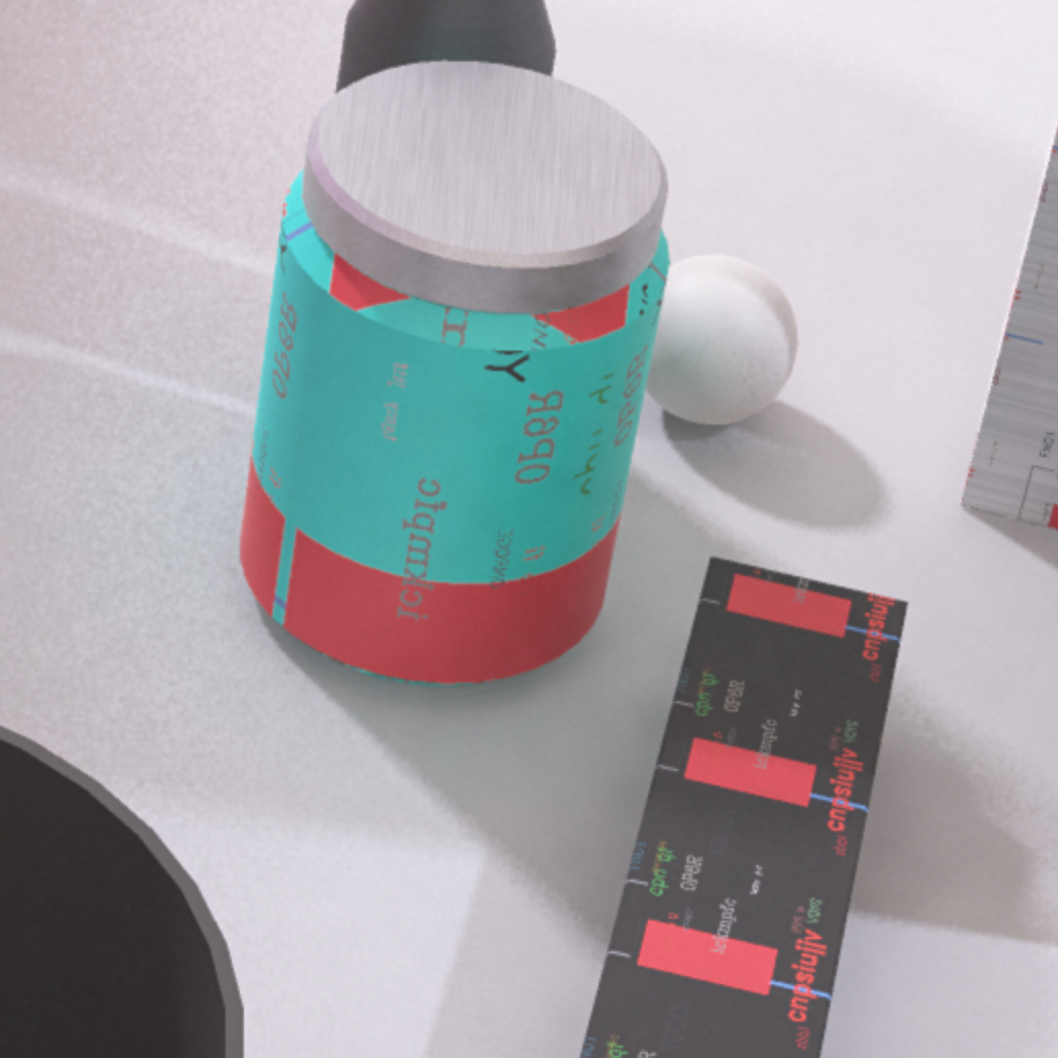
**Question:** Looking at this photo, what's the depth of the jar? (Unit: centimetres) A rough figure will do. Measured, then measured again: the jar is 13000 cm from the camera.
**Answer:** That 13000 cm doesn't fit this picture. I'd estimate 84 cm.

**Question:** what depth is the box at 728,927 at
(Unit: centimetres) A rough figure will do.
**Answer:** Estimated at 80 cm.

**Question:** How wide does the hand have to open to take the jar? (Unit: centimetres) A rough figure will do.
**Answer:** The jar: about 8 cm.

